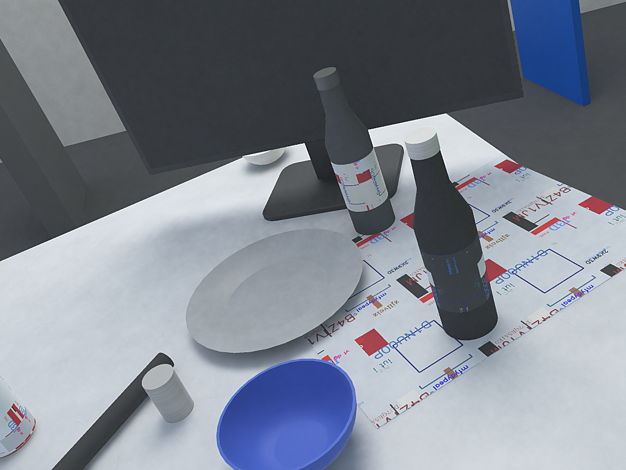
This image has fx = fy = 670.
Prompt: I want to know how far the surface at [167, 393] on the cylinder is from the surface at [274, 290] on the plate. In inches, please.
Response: 8.4in

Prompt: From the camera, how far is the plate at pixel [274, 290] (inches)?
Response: 35.1in

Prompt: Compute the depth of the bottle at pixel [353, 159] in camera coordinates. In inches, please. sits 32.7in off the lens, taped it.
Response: 32.7in

